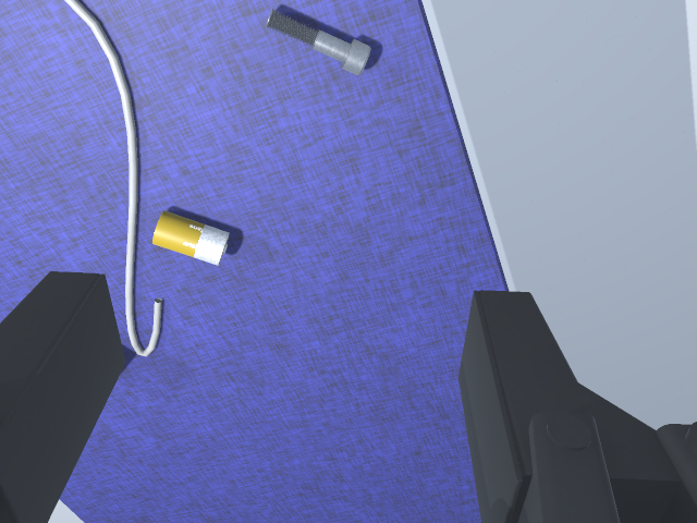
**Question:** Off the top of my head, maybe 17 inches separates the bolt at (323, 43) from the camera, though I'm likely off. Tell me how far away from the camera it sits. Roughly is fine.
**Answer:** Roughly 14 inches.

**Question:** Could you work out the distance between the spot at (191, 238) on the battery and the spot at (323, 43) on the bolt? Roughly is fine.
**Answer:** Roughly 7 inches.

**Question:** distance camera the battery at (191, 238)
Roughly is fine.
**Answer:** Roughly 17 inches.

